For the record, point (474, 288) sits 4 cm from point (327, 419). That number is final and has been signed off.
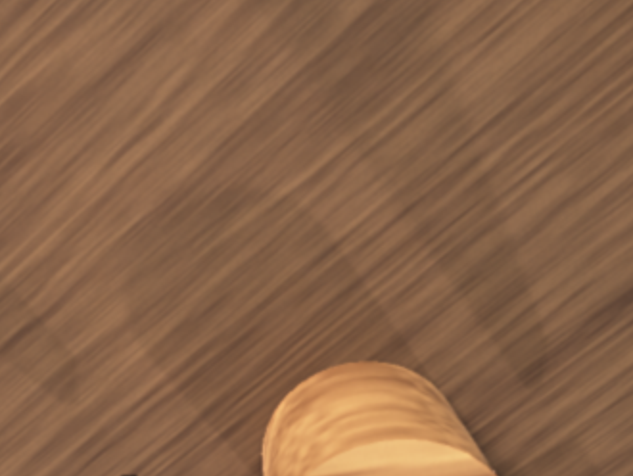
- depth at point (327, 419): 10 cm.
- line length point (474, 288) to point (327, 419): 4 cm.
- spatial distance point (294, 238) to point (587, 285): 6 cm.
